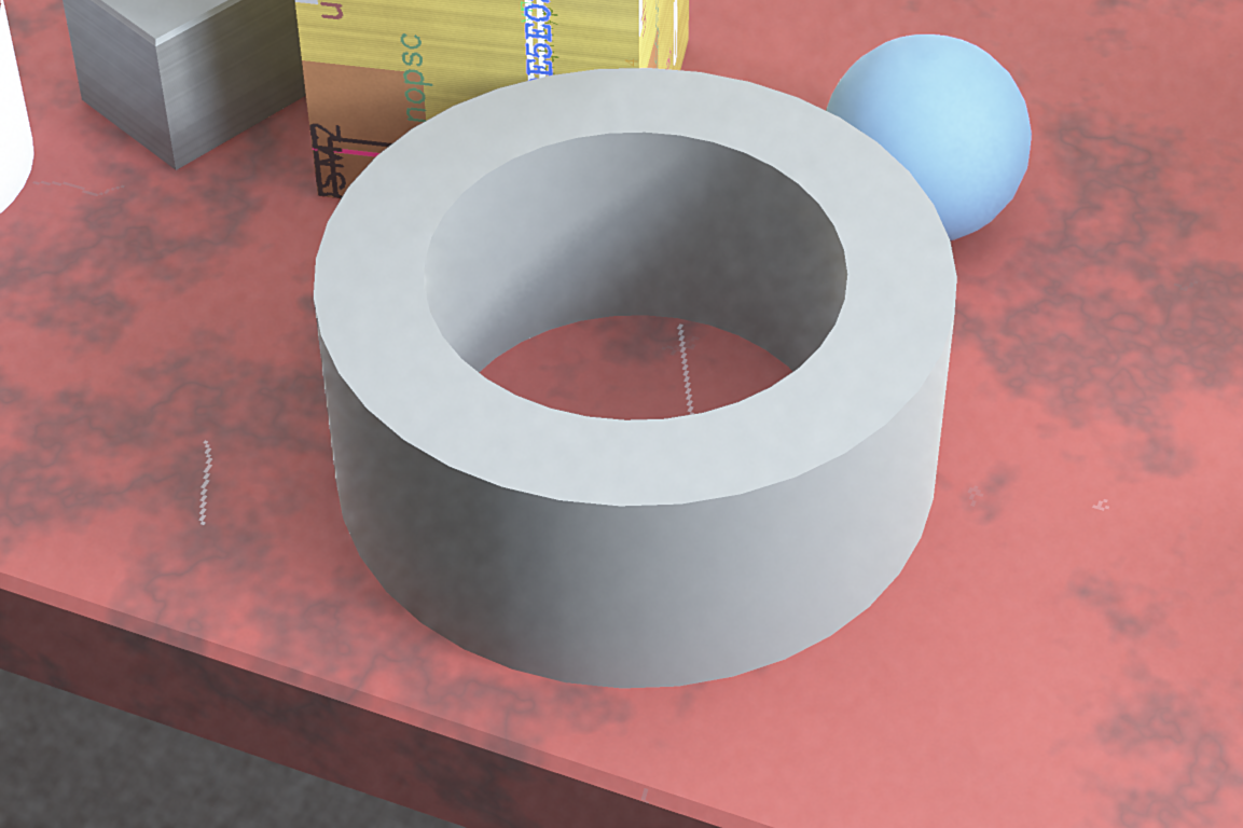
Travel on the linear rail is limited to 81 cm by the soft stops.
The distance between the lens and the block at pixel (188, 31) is 54.3 cm.
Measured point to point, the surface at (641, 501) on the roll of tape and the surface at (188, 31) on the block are 17.2 cm apart.
